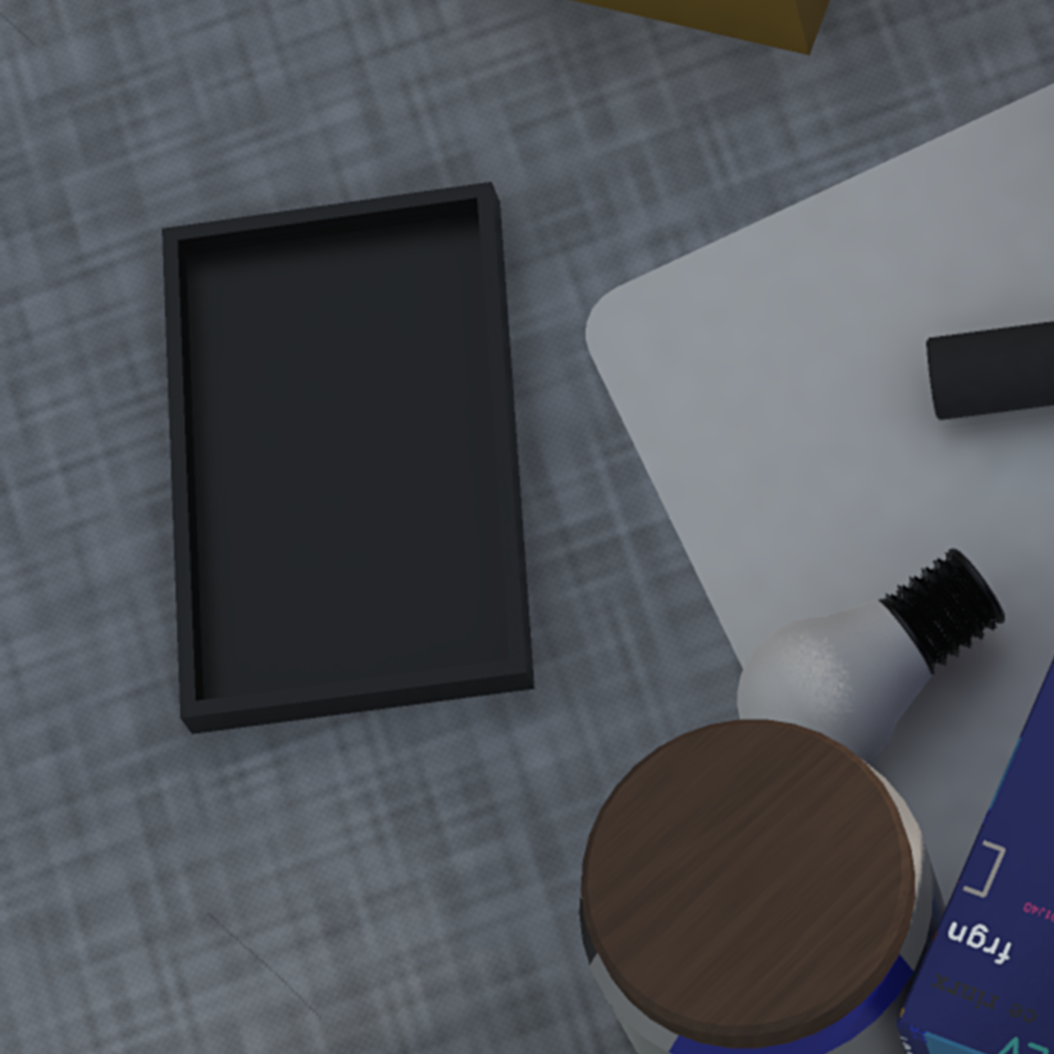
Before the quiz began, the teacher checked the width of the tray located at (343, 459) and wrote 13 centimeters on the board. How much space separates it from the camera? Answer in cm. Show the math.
True span = 13.0 cm, as given
Edge pixels: (170, 469), (516, 445)
Span in the image = sqrt((516 - 170)**2 + (469 - 445)**2) = 347 px
Focal length ~ 4600 px
Depth = focal length * true span / span in the image = 4600 * 13.0 / 347 = 172.3 cm
